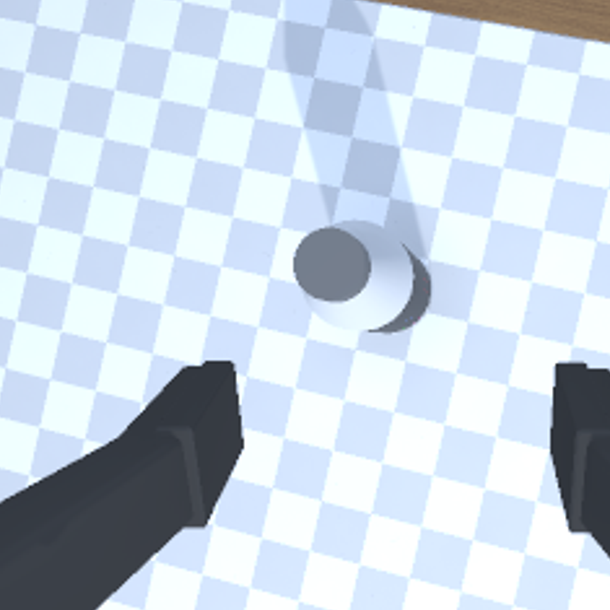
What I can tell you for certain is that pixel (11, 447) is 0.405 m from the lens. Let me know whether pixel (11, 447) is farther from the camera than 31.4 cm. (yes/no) Yes
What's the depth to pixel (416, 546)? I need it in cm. 34.5 cm
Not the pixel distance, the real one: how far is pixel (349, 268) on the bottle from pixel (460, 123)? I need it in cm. 15.2 cm
